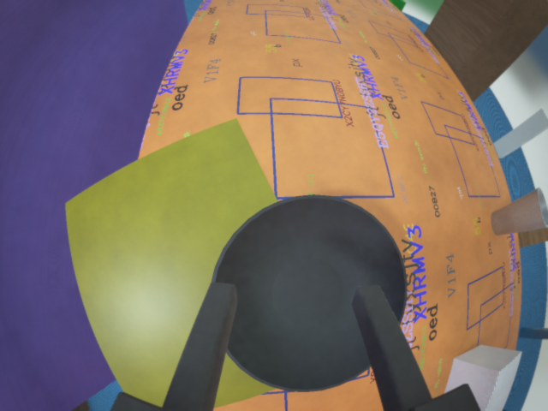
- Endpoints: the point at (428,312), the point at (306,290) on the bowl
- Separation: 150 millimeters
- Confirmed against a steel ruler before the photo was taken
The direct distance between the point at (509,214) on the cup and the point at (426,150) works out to 172 millimeters.
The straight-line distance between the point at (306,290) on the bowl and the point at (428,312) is 150 millimeters.
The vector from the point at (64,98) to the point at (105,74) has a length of 173 millimeters.
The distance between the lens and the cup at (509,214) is 175 millimeters.
